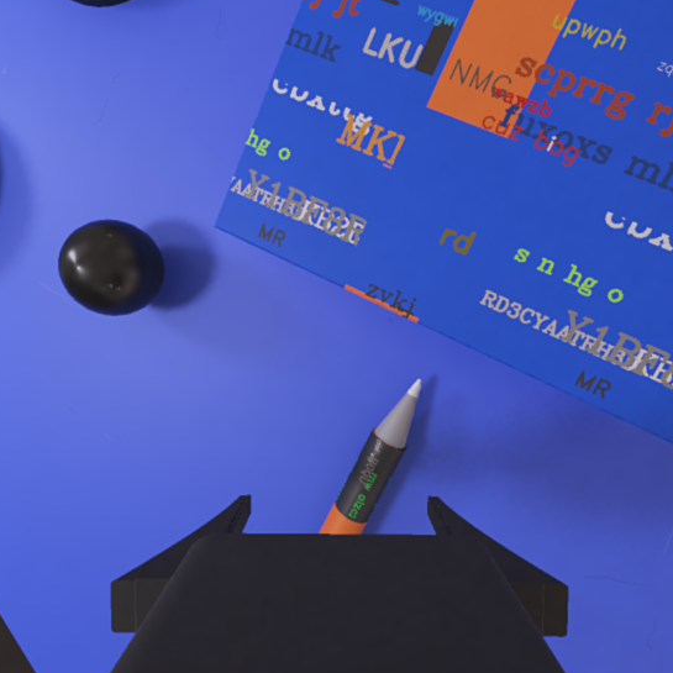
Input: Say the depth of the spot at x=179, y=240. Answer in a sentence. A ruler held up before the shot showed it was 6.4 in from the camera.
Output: Relative to the camera, the spot at x=179, y=240 sits at a depth of 6.4 in.
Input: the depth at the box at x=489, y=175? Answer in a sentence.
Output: The distance from the camera to the box at x=489, y=175 is 4.4 in.
